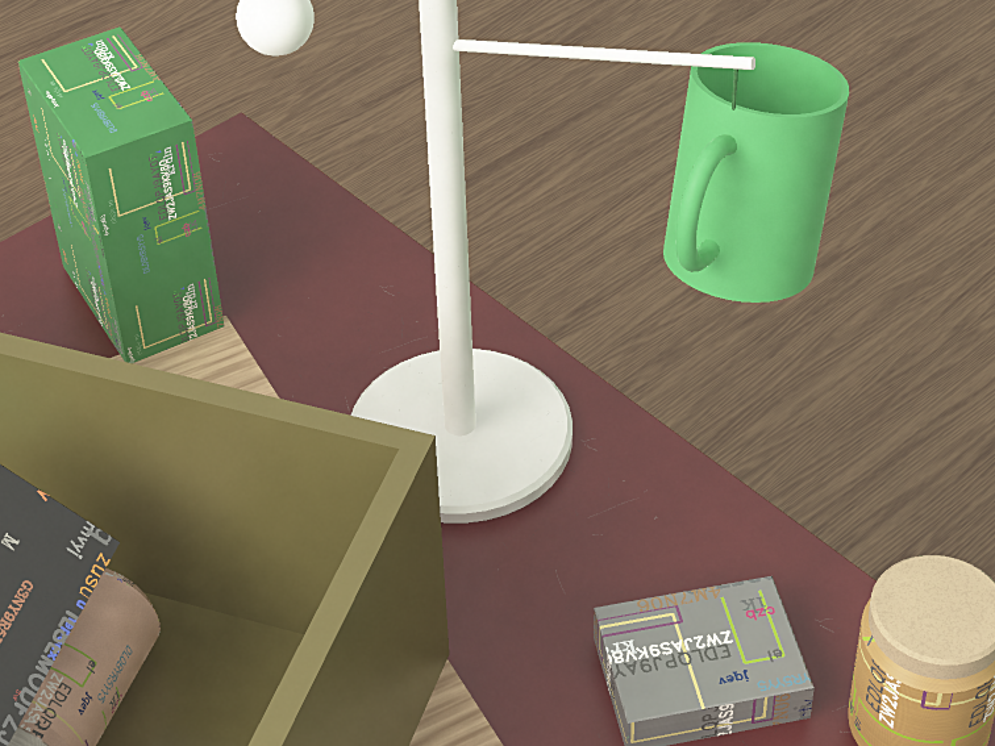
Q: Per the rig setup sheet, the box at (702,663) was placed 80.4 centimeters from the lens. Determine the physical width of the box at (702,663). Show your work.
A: Depth ~ 80.4 cm, as given
Endpoints: (606, 681), (796, 644)
Apparent span = sqrt((796 - 606)**2 + (681 - 644)**2) = 194 px
Focal length ~ 2100 px
Physical span = depth * apparent span / focal length = 80.4 * 194 / 2100 = 7.4 cm
